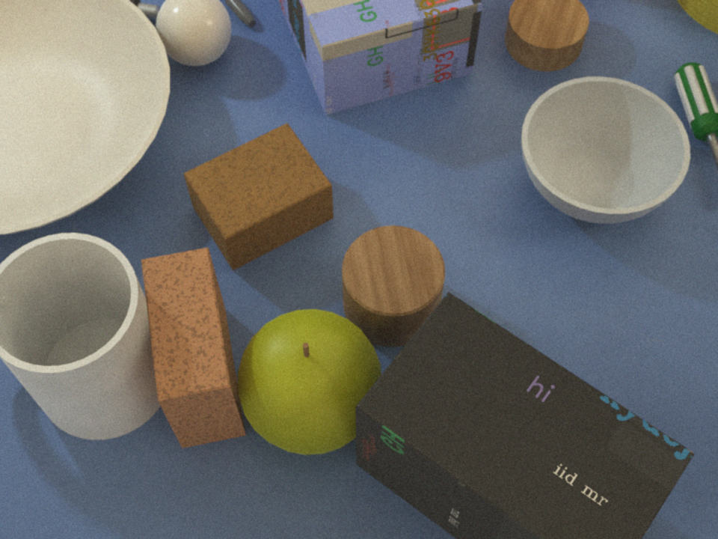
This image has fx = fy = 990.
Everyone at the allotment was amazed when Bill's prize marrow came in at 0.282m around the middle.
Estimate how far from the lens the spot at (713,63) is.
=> 0.583m.
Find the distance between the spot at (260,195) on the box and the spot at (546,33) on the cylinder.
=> 0.198m.
